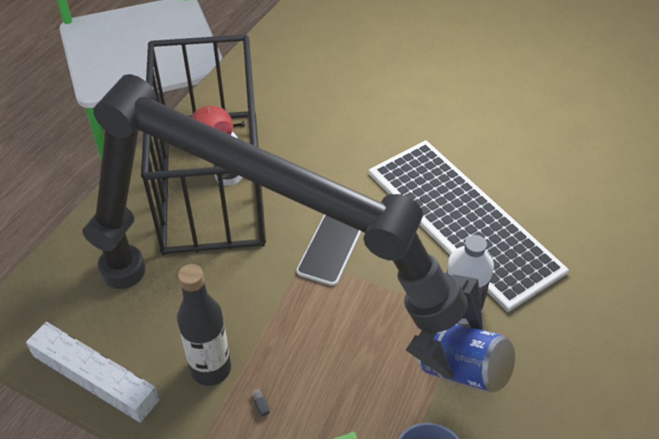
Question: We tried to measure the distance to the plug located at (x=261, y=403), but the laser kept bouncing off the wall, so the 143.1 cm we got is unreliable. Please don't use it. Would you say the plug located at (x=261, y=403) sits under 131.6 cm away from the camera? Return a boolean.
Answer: true

